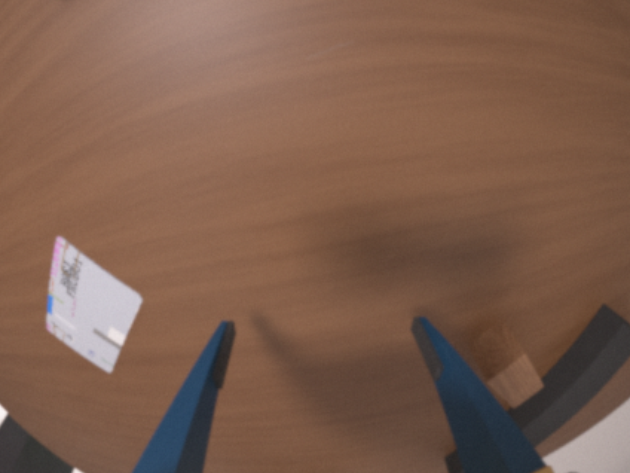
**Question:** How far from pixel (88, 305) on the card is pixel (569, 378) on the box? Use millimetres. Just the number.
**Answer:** 325

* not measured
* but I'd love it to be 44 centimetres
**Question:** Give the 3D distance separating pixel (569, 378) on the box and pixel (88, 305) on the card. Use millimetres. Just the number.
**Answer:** 325

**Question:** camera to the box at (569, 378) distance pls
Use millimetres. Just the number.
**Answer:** 146

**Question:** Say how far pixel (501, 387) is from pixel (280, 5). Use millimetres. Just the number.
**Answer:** 196

